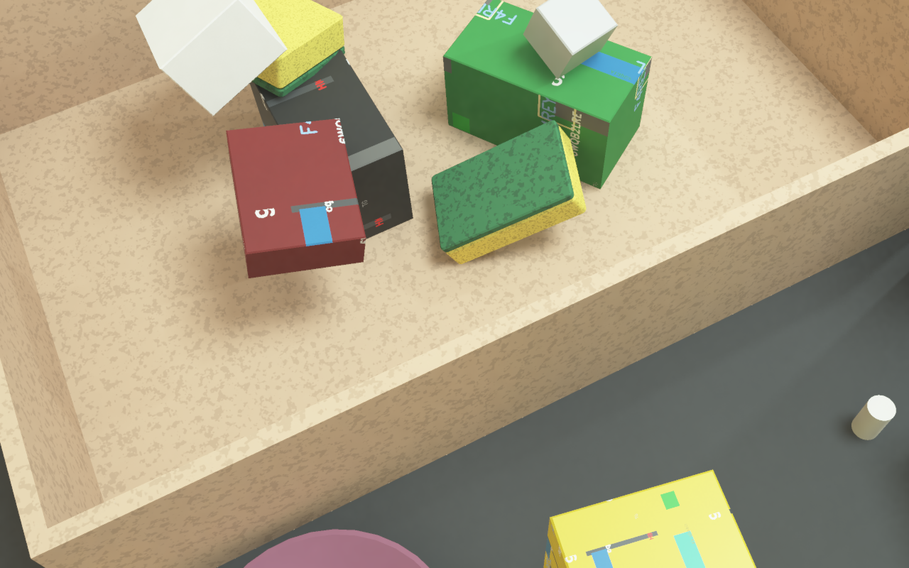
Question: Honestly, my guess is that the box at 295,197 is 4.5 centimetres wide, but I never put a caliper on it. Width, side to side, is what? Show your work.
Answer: Distance from the camera ≈ 55.6 cm
Opposite edges: (237, 205), (354, 186)
Span in pixels = √((354 - 237)² + (205 - 186)²) = 119 px
Focal length ≈ 960 px
Physical span = distance from the camera · span in pixels / focal length = 55.6 · 119 / 960 = 6.9 cm
